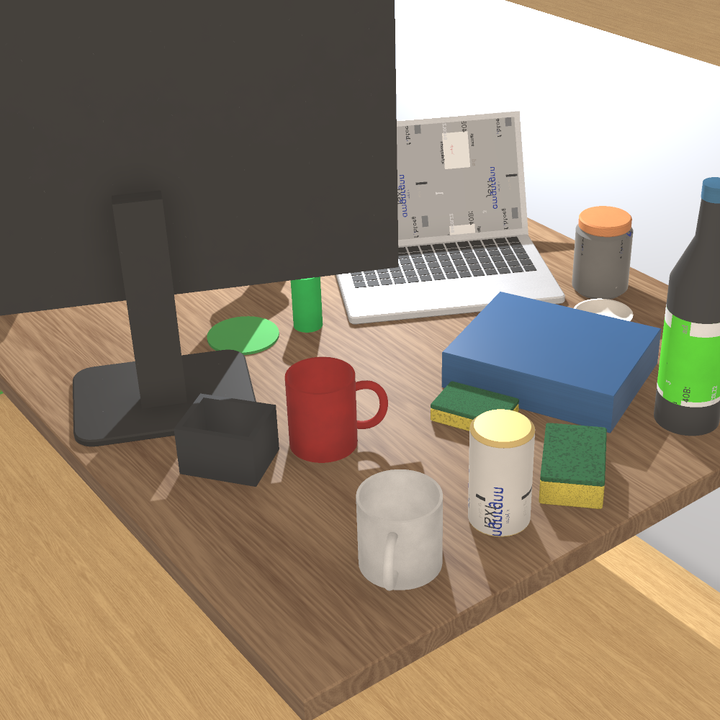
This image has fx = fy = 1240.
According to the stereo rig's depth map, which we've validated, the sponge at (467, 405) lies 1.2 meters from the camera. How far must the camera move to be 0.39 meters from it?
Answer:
0.81 meters
